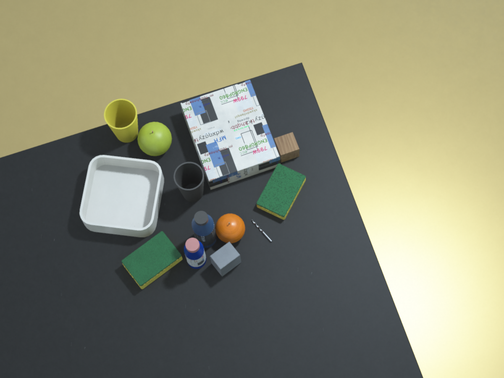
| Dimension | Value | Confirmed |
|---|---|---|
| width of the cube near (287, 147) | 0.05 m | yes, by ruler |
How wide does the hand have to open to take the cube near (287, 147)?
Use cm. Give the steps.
Real size: about 5.0 cm (given)
No estimate is needed, so the answer is 5.0 cm.
